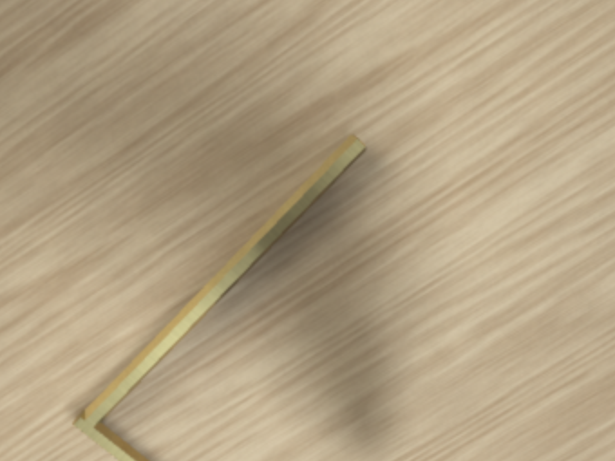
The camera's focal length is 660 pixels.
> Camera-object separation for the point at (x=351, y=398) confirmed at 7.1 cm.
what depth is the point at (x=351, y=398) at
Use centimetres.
7.1 cm
